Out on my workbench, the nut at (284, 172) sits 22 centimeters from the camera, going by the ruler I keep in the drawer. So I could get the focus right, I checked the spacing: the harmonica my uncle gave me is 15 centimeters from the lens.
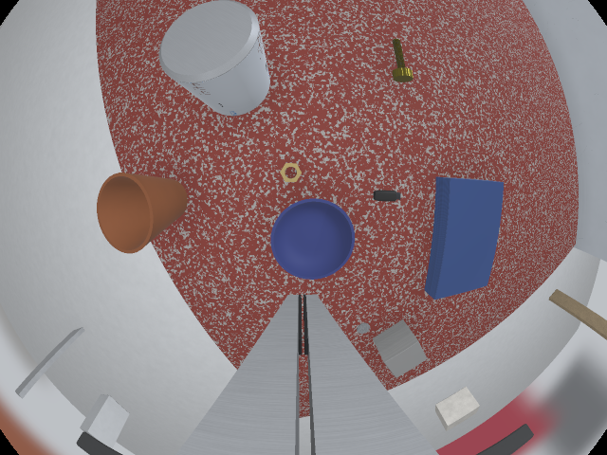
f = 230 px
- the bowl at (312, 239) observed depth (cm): 24.5
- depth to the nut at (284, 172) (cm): 22
